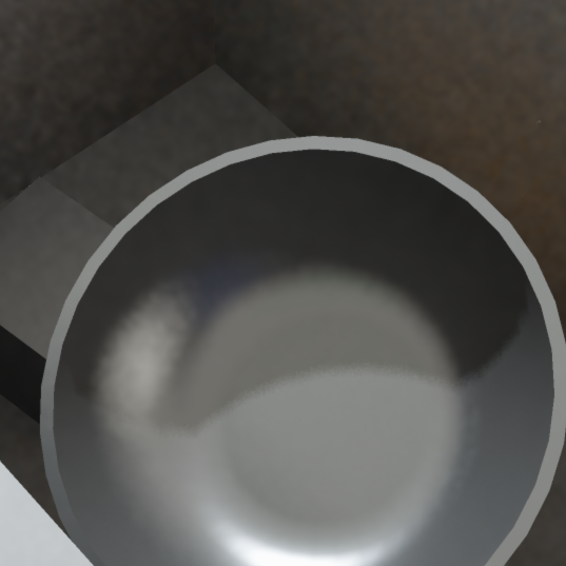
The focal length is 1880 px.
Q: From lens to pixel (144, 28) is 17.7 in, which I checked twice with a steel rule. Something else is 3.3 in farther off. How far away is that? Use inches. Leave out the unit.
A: 21
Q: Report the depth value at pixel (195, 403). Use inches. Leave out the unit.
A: 14
